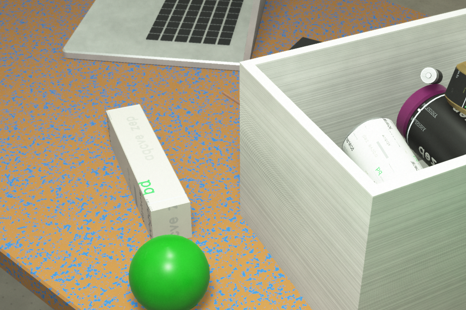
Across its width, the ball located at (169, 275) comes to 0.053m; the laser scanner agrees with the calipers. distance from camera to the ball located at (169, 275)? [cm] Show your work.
True size ≈ 5.3 cm (as stated)
Edges: (140, 303), (198, 246)
Size in pixels = √((198 − 140)² + (303 − 246)²) = 81 px
Focal length ≈ 760 px
Depth = focal length × true size / size in pixels = 760 × 5.3 / 81 = 49.7 cm
